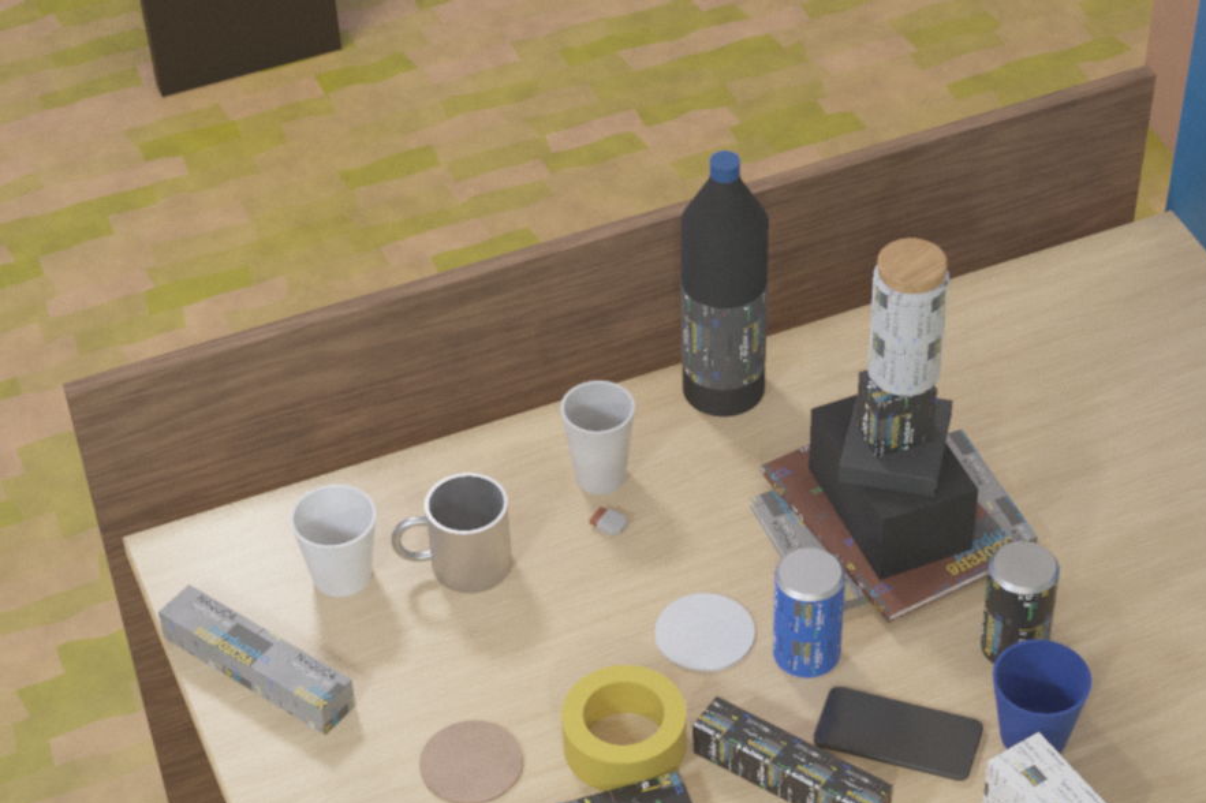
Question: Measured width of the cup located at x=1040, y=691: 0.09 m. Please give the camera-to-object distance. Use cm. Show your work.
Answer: Physical size ≈ 9.0 cm (given)
Edge pixels: (994, 691), (1086, 699)
Size in the image = √((1086 − 994)² + (699 − 691)²) = 92 px
Focal length ≈ 2670 px
Distance = focal length × physical size ÷ size in the image = 2670 × 9.0 ÷ 92 = 261.2 cm
